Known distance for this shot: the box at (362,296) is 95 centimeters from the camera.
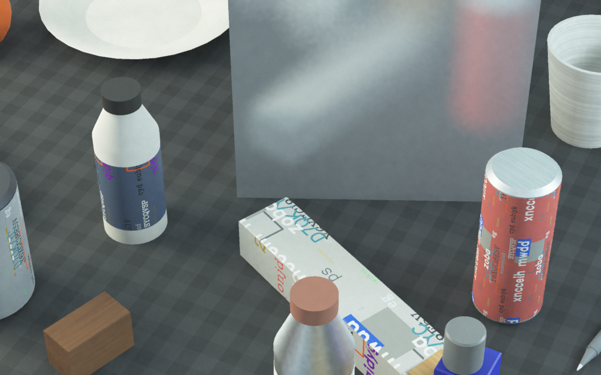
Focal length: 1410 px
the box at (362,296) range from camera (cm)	95
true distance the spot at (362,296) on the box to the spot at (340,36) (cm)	18
